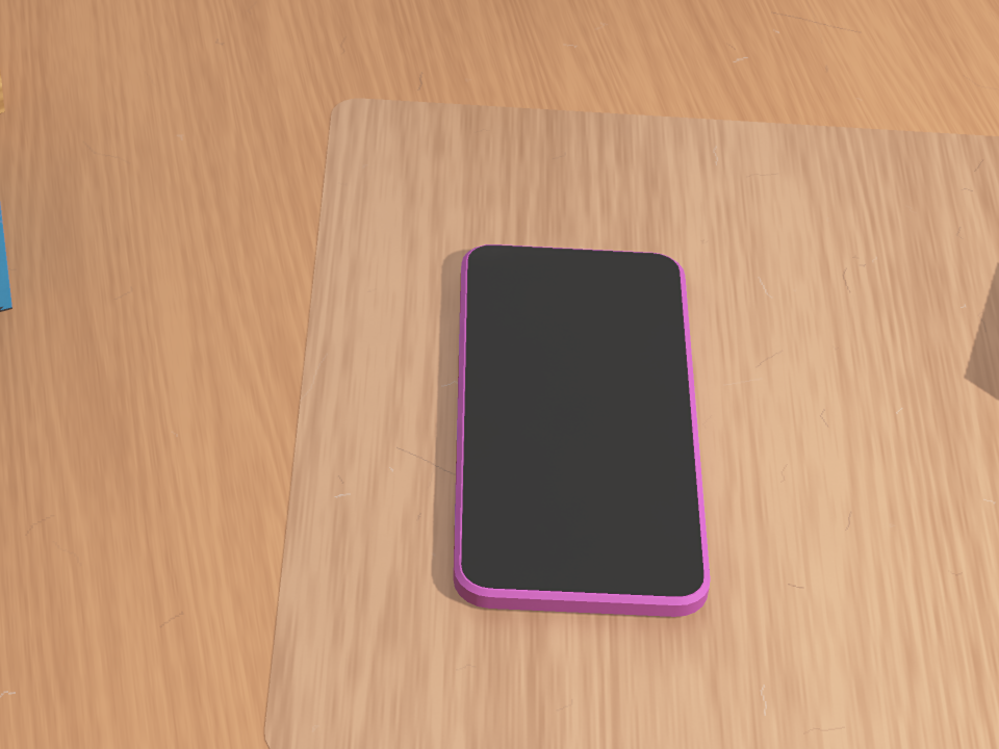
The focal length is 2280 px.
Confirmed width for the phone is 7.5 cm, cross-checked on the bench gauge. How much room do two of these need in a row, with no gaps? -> 15 cm
